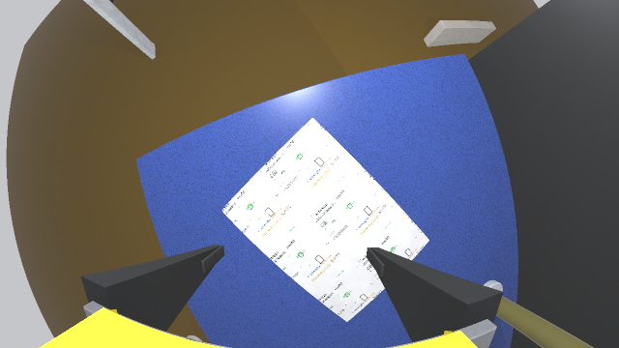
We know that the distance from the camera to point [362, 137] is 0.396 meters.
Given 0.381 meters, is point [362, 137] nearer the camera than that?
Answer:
no
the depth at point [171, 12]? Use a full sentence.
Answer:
Relative to the camera, point [171, 12] sits at a depth of 1.437 meters.
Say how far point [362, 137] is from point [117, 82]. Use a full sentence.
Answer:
From point [362, 137] to point [117, 82] it is 2.229 meters.
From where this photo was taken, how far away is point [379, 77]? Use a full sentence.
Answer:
Measured from the camera, point [379, 77] is 0.402 meters away.
